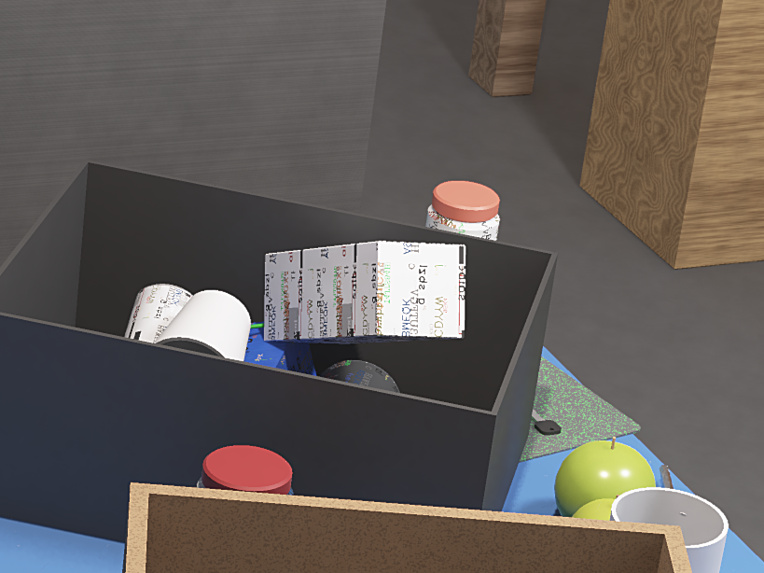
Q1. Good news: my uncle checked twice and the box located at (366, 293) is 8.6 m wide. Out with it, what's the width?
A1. 8.6 m can't be right. It looks like about 0.08 m.

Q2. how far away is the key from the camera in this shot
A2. about 2.56 m

